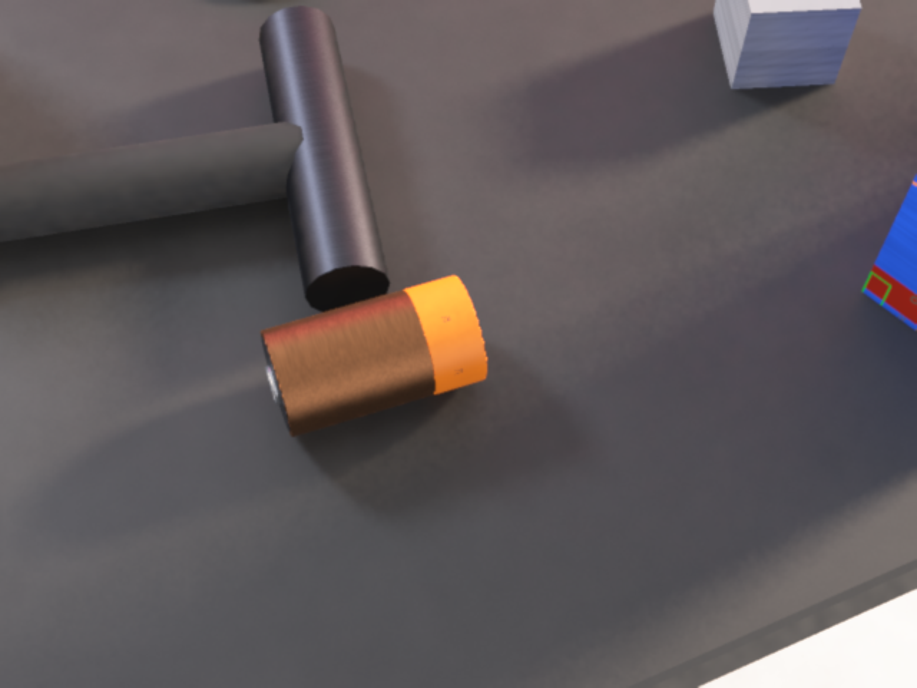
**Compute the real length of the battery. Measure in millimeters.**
approx. 63mm

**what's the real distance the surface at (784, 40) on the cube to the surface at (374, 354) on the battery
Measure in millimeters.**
approx. 189mm

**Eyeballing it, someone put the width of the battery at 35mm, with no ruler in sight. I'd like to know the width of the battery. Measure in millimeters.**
approx. 32mm

